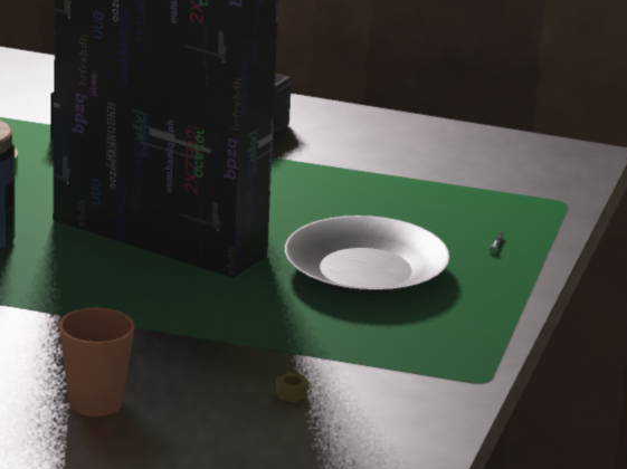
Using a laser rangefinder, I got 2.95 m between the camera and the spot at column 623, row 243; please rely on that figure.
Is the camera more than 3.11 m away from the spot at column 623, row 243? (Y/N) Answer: N.
